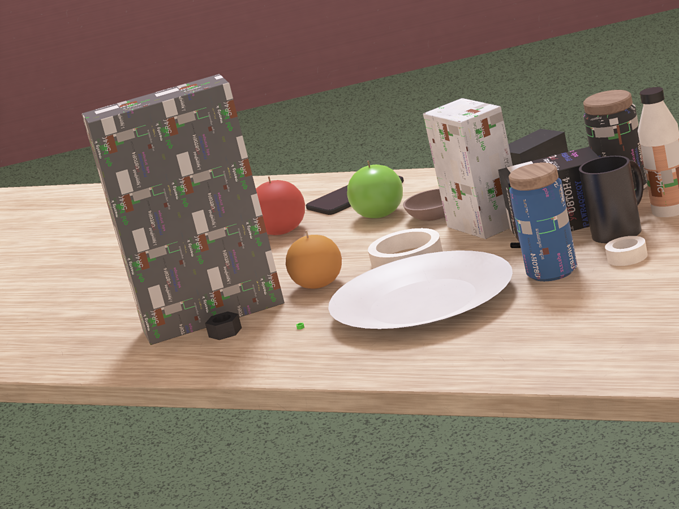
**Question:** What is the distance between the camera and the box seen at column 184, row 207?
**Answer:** 2.38 m

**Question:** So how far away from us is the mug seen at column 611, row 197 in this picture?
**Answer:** 2.37 m

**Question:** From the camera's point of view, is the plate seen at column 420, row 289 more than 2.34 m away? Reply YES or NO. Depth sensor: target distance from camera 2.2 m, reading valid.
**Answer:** NO

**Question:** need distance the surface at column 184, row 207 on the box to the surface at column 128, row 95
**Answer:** 3.18 m

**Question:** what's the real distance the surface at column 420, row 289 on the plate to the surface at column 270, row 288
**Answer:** 0.19 m

